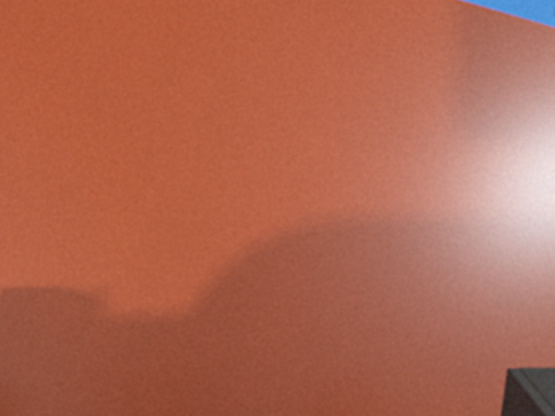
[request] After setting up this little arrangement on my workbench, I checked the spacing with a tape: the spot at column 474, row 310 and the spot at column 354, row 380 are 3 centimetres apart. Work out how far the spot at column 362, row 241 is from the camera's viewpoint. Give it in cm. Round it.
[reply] That's 14 centimetres.
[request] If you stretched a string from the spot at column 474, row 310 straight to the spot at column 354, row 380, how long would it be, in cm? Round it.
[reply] 3 centimetres
